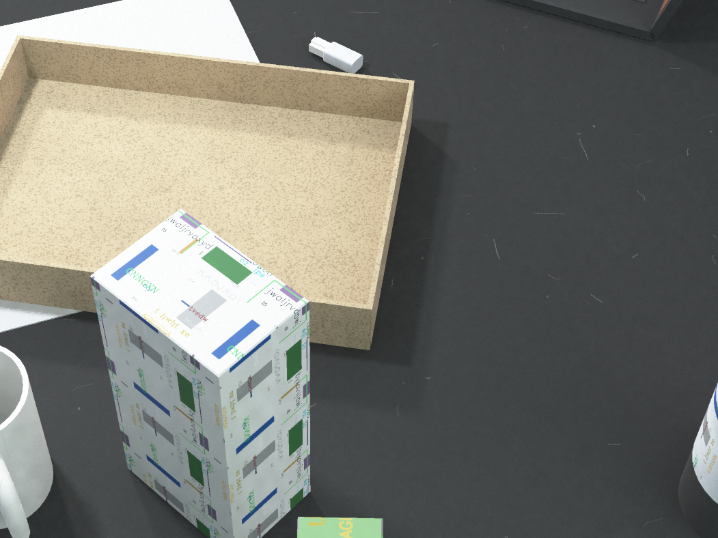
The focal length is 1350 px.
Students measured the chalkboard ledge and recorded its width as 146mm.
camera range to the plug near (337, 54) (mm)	1049
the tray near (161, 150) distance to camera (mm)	989
